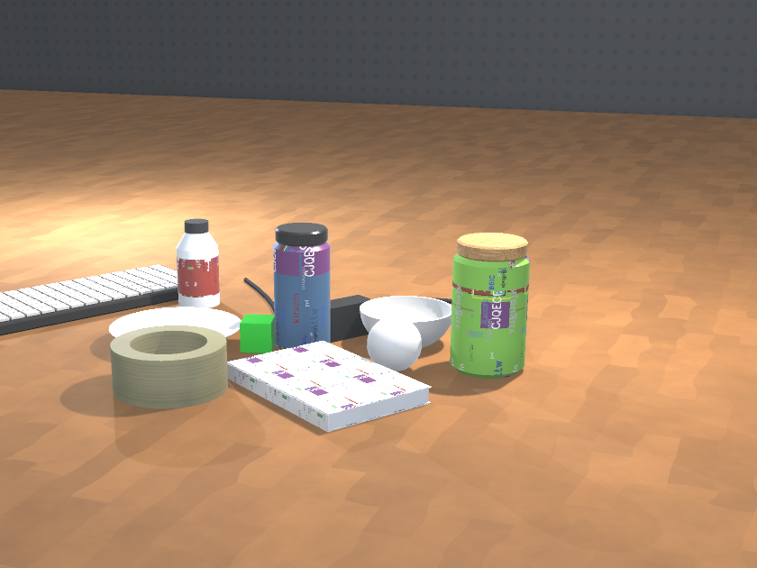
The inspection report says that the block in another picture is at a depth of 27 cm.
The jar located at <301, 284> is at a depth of 116 cm.
